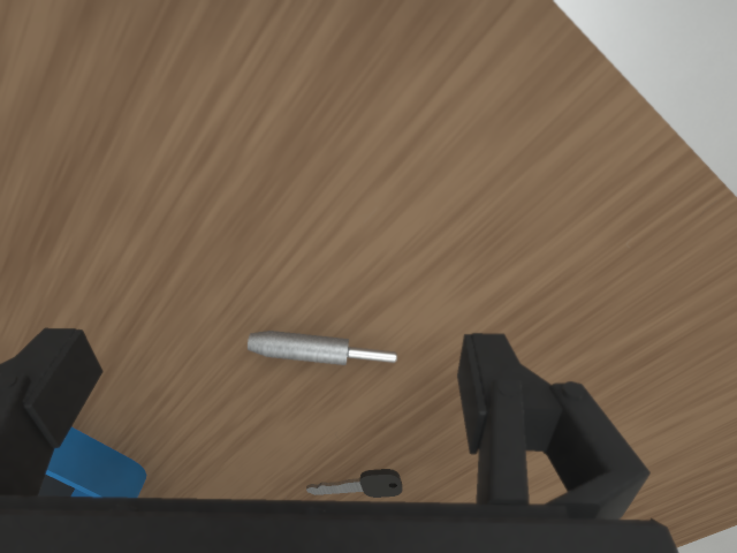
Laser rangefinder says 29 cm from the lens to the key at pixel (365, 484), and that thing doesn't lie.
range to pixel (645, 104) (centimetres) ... 16
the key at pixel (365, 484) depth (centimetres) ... 29
